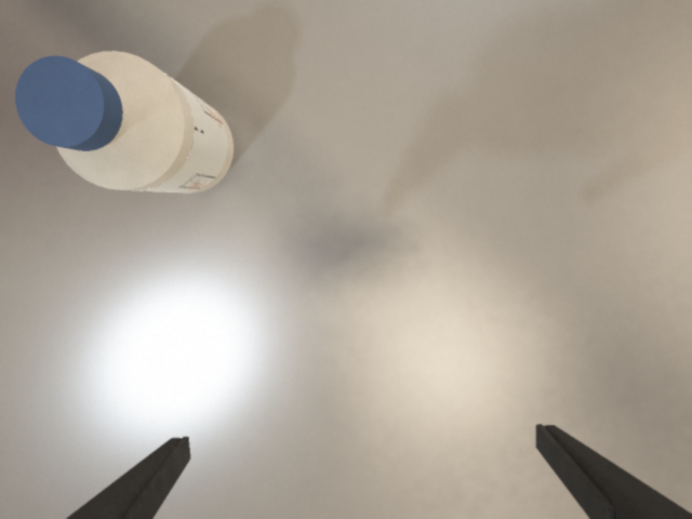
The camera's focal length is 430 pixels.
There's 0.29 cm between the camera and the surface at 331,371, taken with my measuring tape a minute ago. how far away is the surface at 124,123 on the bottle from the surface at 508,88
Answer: 0.219 m
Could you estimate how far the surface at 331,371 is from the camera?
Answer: That 0.29 cm doesn't fit this picture. I'd estimate 0.29 m.
